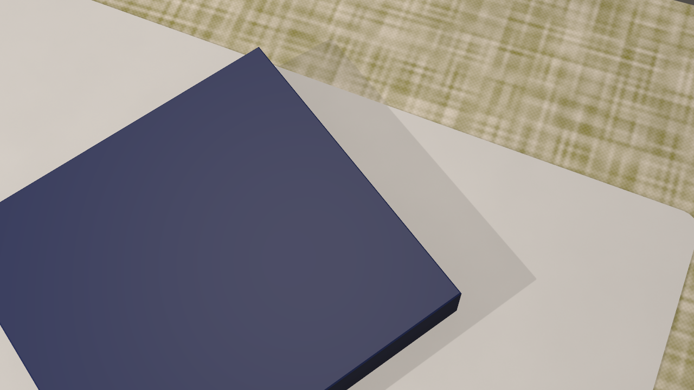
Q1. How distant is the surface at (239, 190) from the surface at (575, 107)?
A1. about 0.223 metres

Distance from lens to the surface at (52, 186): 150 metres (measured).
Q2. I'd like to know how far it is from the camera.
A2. It looks closer to 0.559 metres, so I'd double-check that 150 metres.

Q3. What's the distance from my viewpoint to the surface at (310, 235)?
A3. about 0.544 metres

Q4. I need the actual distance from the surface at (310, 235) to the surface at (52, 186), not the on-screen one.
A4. about 0.155 metres

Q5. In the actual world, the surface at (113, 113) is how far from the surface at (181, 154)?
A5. about 0.077 metres

